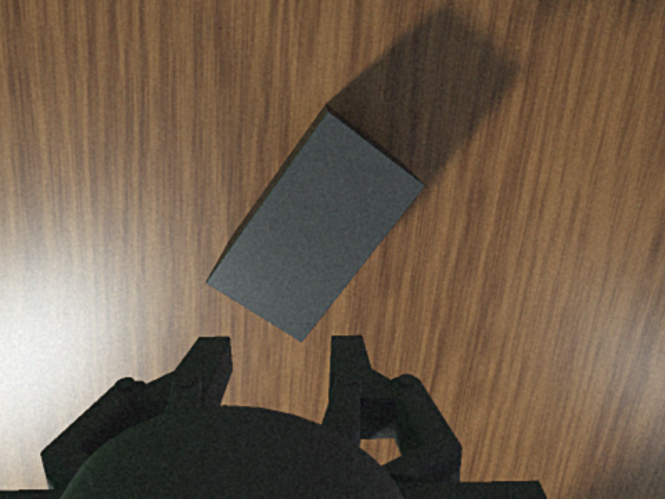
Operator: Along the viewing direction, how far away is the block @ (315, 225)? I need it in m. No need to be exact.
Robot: roughly 0.24 m
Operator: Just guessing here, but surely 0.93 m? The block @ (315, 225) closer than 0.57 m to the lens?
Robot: yes
